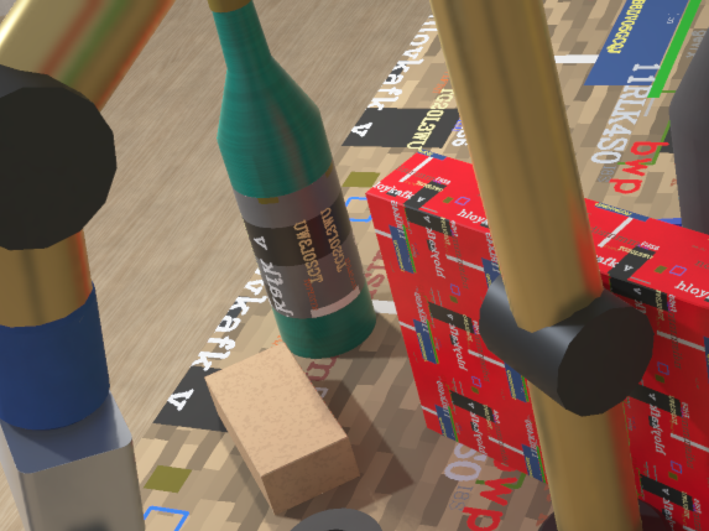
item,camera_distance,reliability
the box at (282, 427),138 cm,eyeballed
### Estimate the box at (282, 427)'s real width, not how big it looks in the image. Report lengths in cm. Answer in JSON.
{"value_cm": 7}

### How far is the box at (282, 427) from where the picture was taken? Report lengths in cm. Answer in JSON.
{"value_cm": 101}

